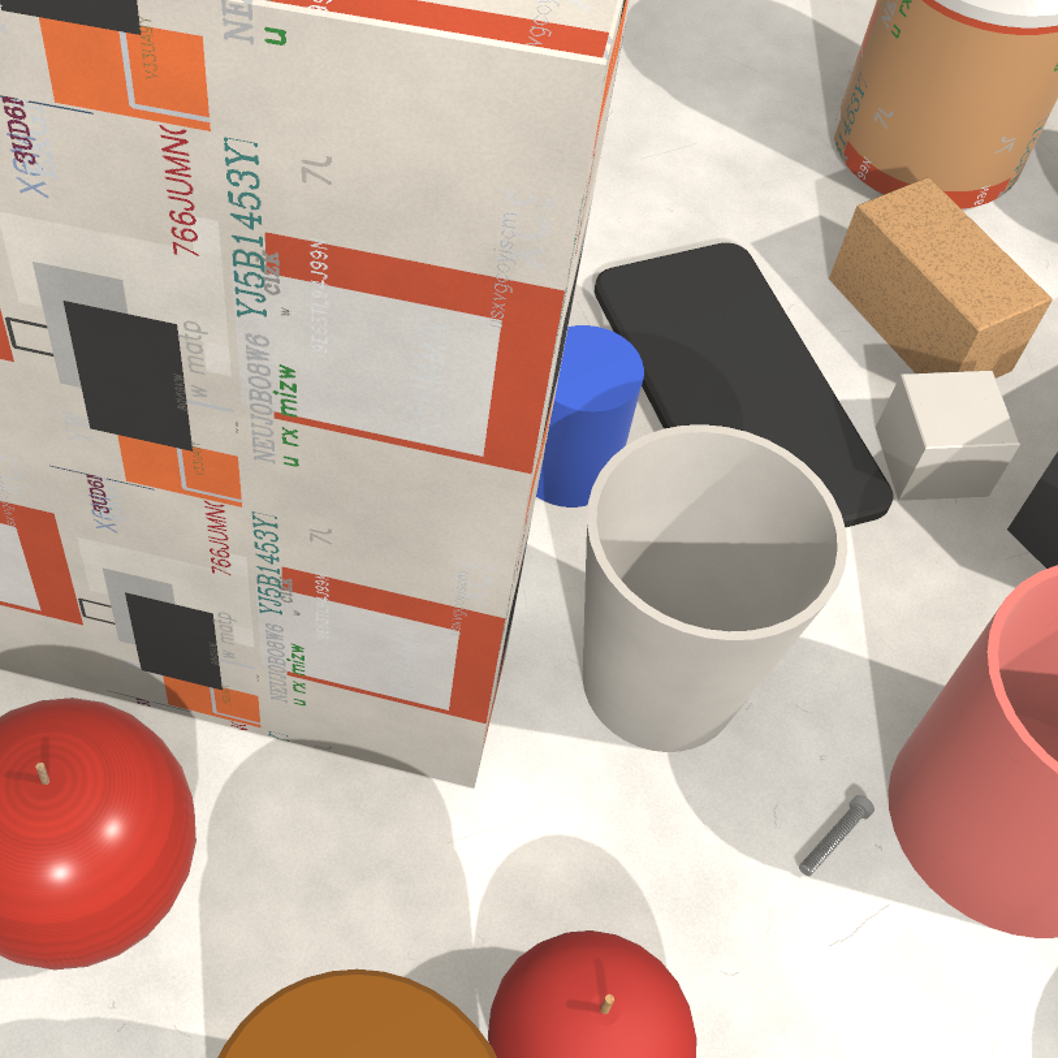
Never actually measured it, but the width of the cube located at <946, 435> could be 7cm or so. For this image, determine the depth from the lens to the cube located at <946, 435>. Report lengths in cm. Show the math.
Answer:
True size ≈ 5.0 cm
Edge pixels: (879, 438), (1015, 432)
Apparent size = √((1015 − 879)² + (438 − 432)²) = 136 px
Focal length ≈ 1570 px
Distance from the camera = focal length × true size ÷ apparent size = 1570 × 5.0 ÷ 136 = 57.7 cm
